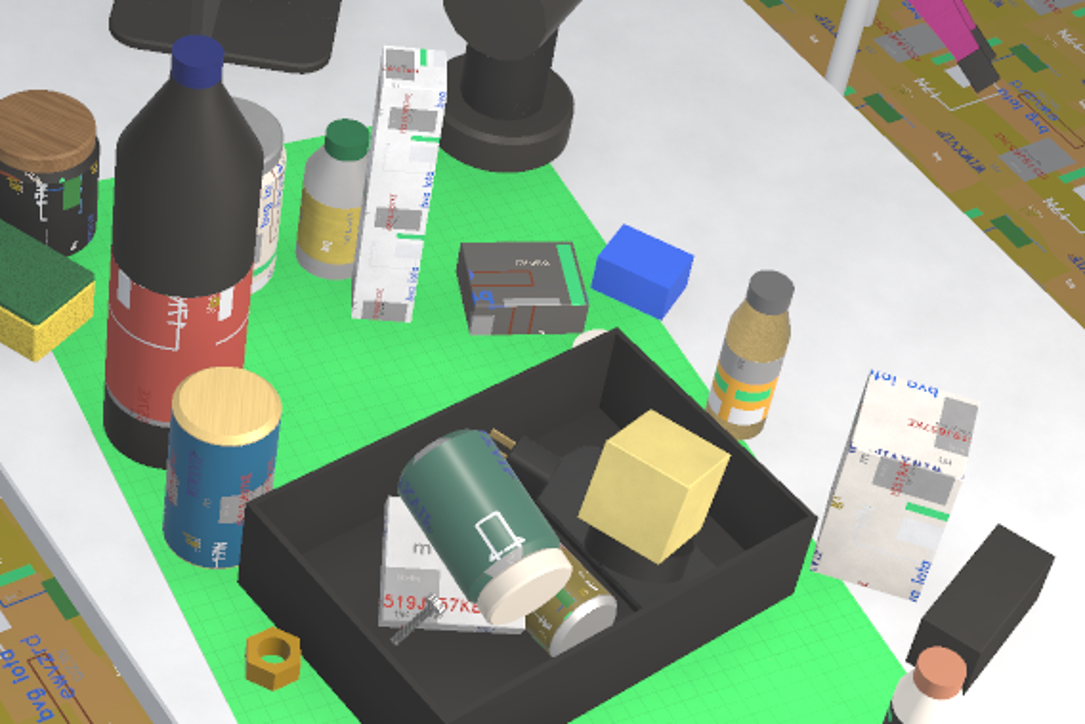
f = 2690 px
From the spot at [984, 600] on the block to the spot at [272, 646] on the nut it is 45 cm.
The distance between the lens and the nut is 164 cm.
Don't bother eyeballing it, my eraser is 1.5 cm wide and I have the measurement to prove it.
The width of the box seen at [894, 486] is 8 cm.
